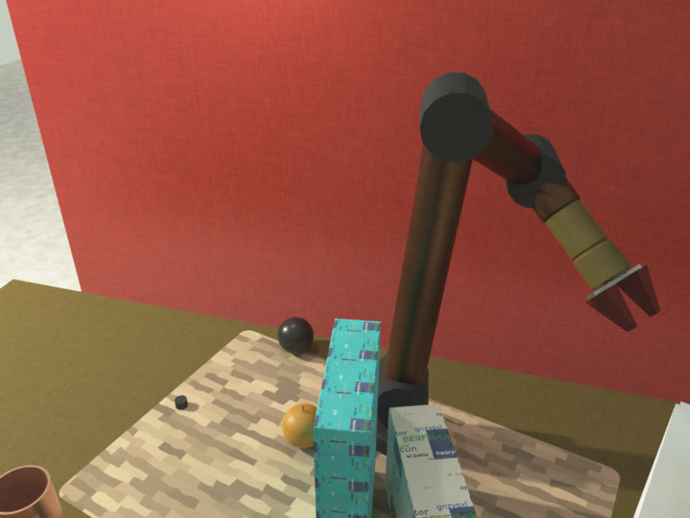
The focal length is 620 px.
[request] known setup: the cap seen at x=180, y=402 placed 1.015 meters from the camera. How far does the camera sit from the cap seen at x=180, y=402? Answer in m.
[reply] 1.015 meters.
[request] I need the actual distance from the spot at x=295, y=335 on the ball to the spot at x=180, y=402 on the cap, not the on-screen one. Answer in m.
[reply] 0.223 meters.
